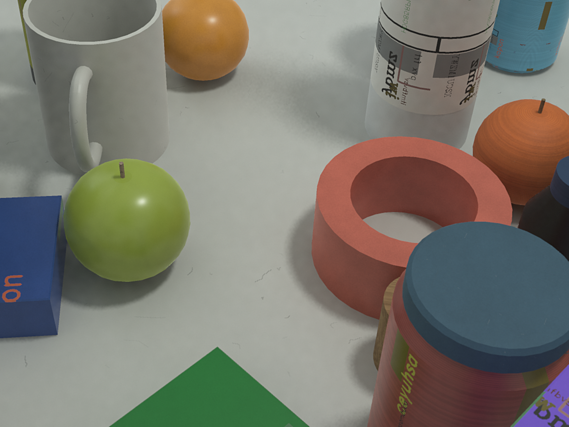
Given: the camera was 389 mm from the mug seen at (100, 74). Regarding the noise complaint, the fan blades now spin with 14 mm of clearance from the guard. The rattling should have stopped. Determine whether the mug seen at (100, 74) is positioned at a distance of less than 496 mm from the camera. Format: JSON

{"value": true}

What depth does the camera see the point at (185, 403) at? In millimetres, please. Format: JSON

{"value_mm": 314}

